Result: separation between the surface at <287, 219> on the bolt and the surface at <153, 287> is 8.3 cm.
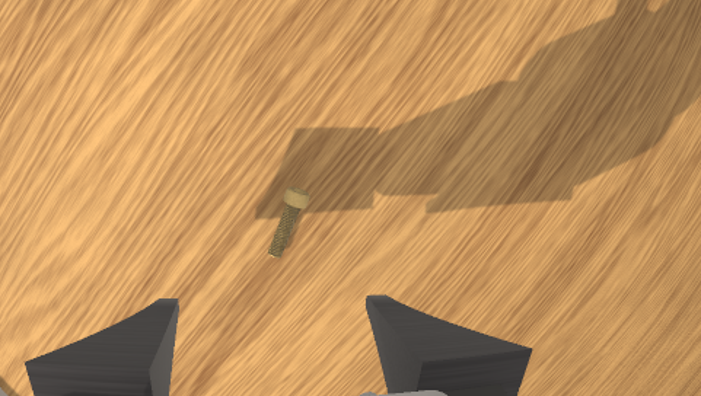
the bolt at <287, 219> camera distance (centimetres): 25.1
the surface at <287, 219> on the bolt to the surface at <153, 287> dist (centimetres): 8.3
